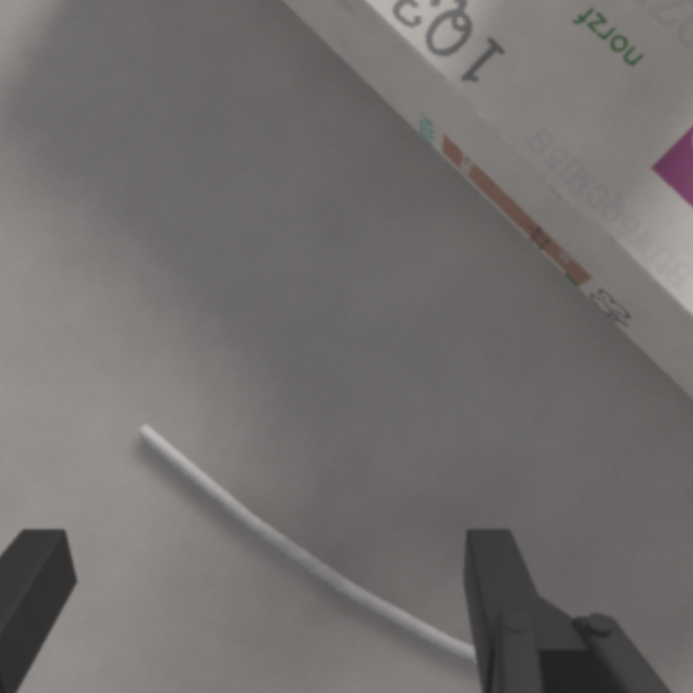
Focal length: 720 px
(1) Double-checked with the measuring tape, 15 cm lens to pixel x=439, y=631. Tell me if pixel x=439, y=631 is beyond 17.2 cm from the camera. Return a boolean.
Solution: False
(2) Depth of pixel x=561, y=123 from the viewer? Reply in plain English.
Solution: It's 11.7 cm away.
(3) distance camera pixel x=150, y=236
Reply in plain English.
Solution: Depth: 16.2 cm.
